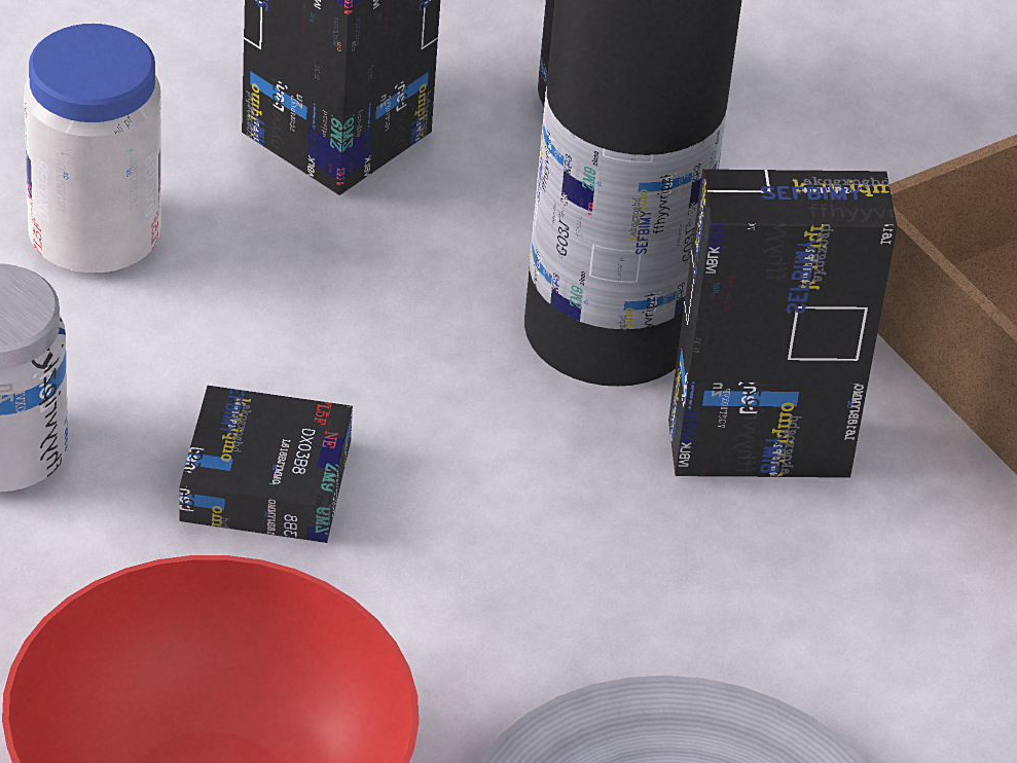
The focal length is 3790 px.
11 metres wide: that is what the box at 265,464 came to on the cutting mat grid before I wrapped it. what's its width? About 0.08 metres, going by the photo. Is 11 metres a typo?
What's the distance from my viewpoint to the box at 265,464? roughly 1.84 metres
